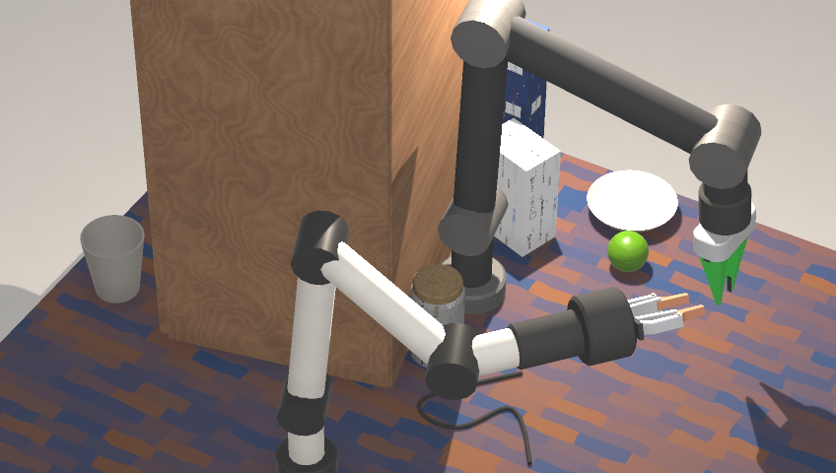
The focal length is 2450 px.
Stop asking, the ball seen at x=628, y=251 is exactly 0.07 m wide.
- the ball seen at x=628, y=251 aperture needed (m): 0.07
